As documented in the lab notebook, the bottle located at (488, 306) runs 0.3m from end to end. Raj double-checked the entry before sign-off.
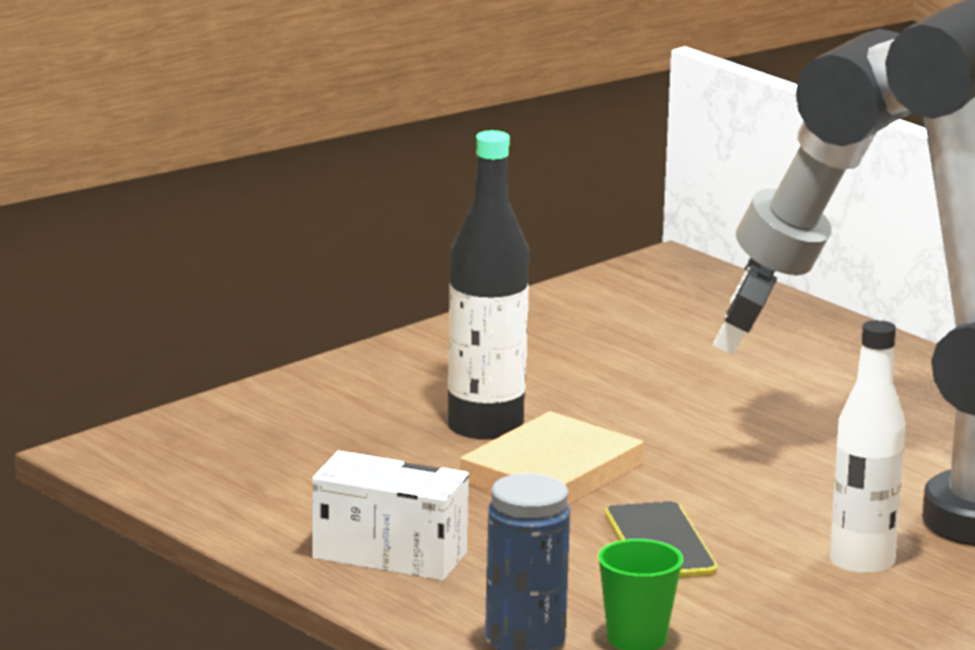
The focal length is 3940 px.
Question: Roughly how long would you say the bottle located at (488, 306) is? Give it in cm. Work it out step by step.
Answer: Physical size ~ 30.0 cm (as stated)
Answer: 30.0 cm
